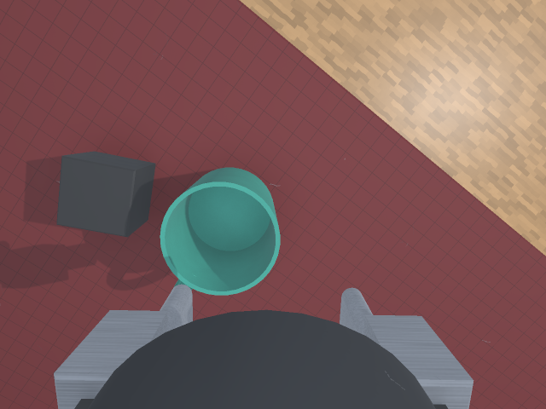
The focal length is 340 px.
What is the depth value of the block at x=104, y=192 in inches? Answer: About 9.6 in.
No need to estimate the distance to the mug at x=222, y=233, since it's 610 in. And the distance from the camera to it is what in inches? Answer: Roughly 11.9 in. The 610 in figure must have the wrong number or unit.
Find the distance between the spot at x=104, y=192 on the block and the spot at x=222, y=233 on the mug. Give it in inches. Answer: About 4 in.
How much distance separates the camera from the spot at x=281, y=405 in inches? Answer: About 1.7 in.
